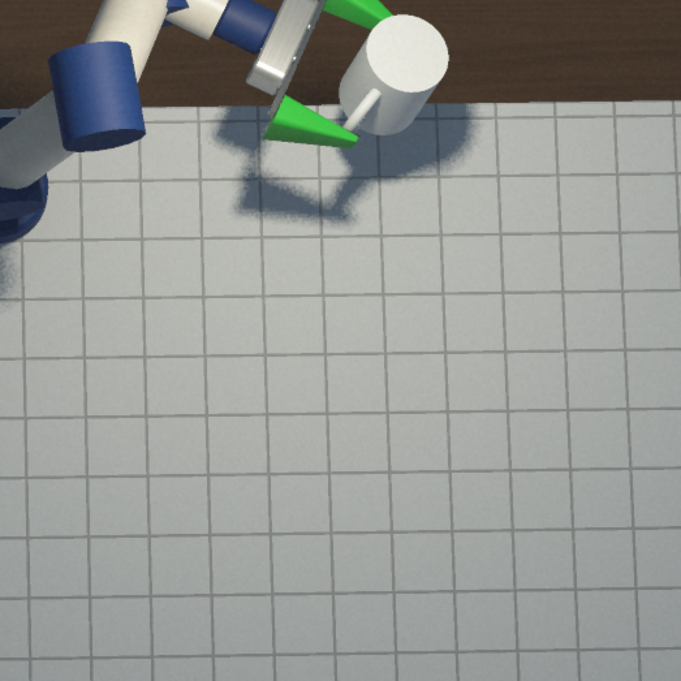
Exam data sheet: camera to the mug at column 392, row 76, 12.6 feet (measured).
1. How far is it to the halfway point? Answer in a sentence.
That would be 6.3 feet.
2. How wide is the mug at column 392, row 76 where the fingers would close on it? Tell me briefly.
0.2 feet
